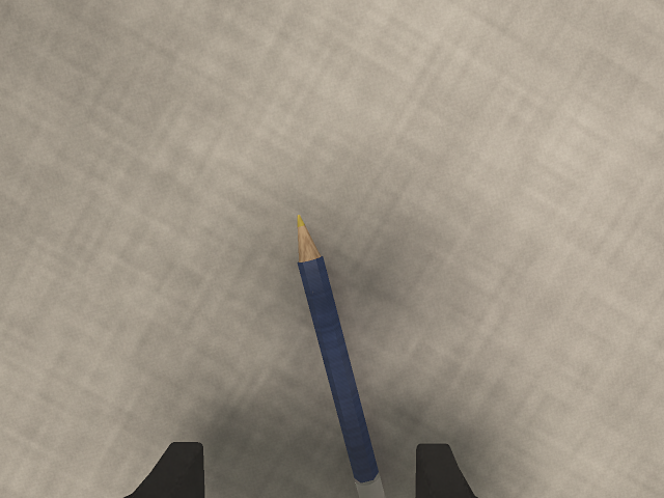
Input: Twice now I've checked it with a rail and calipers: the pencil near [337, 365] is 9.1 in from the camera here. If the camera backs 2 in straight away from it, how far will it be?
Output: 11.1 in
